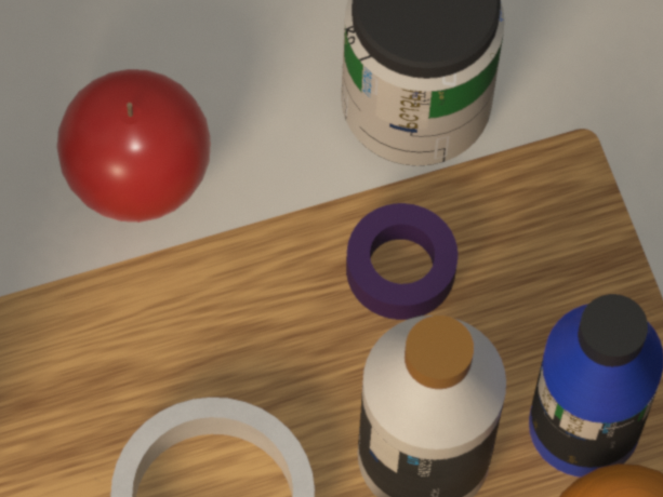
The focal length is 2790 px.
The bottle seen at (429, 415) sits 1.24 meters from the camera.
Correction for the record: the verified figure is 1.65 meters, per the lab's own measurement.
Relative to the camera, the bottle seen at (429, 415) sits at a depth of 1.65 meters.
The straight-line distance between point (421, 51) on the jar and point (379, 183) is 0.15 meters.
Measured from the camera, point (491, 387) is 1.67 meters away.
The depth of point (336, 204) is 1.87 meters.
